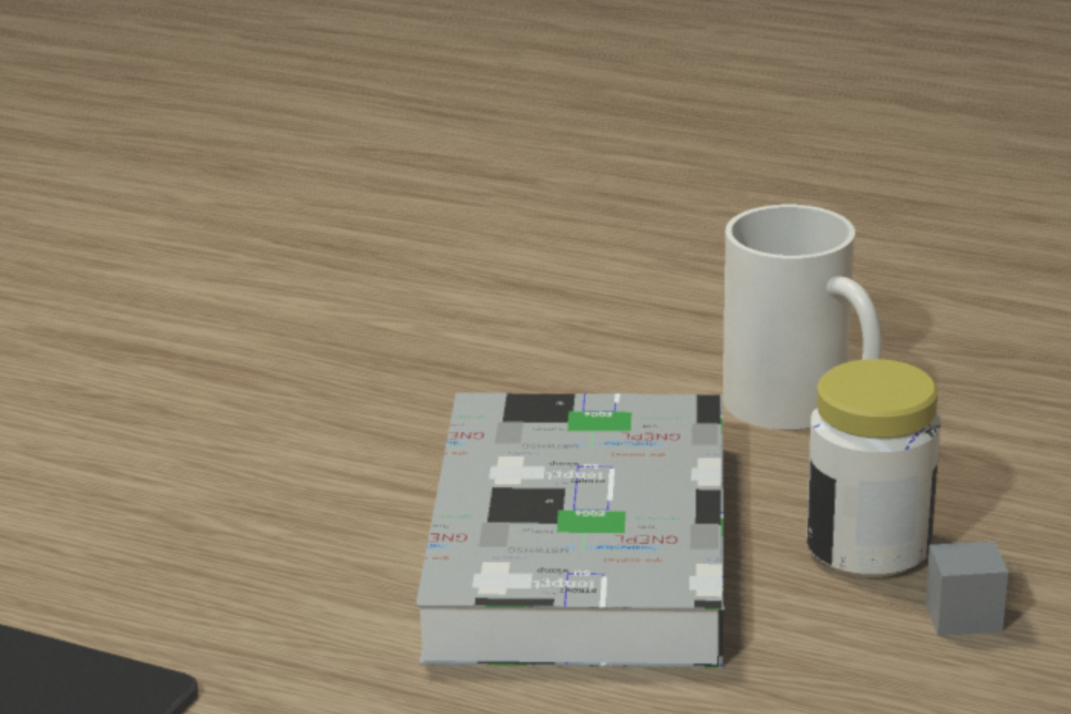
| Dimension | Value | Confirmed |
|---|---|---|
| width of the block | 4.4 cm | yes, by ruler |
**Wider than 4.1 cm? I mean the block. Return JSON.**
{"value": true}

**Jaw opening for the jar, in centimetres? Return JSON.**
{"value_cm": 7.5}

